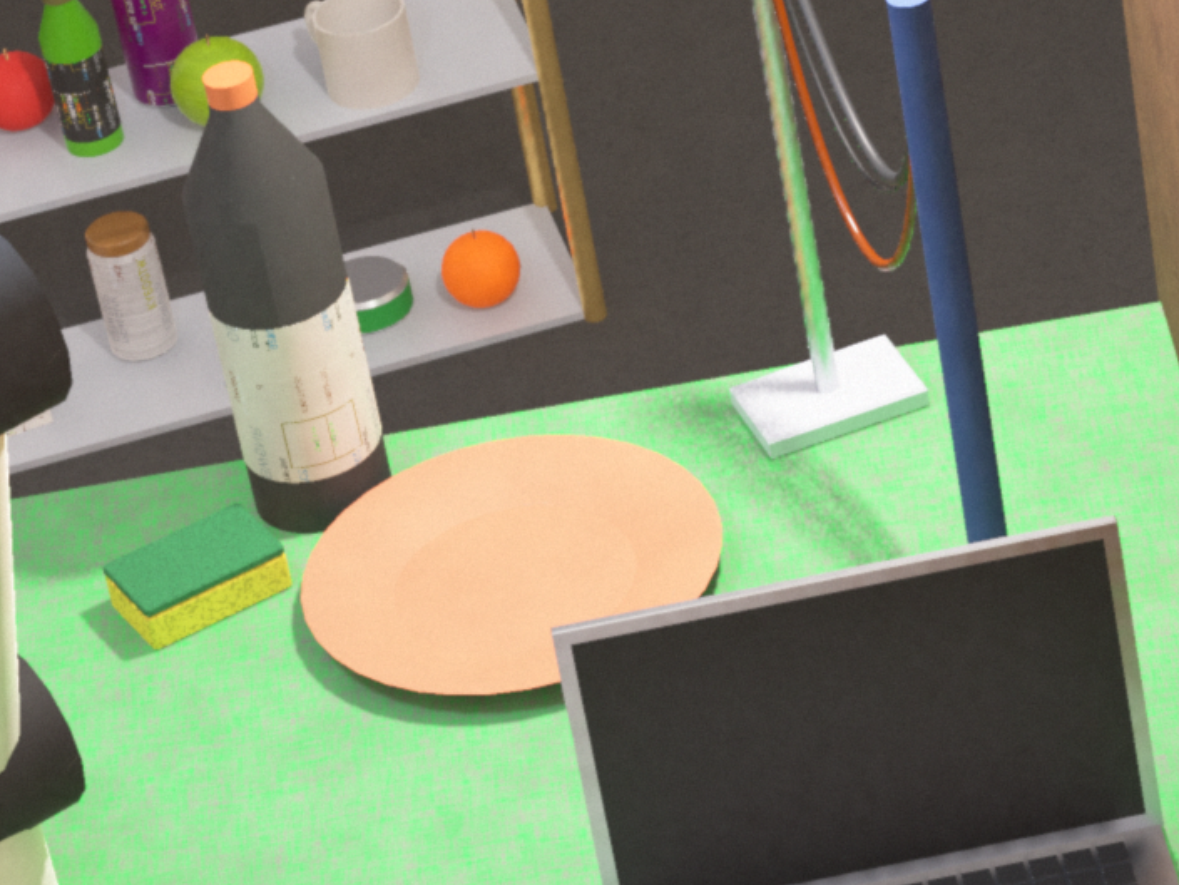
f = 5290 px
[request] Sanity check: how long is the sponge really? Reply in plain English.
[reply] Maybe 0.1 meters.
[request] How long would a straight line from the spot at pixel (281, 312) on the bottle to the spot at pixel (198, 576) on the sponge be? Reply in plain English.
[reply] Around 0.17 meters.
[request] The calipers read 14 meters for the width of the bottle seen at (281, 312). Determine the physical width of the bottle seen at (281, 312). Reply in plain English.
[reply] That 14 meters doesn't fit this picture. I'd estimate 0.09 meters.
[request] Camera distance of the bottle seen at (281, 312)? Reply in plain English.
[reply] The bottle seen at (281, 312) sits about 3.21 meters away.
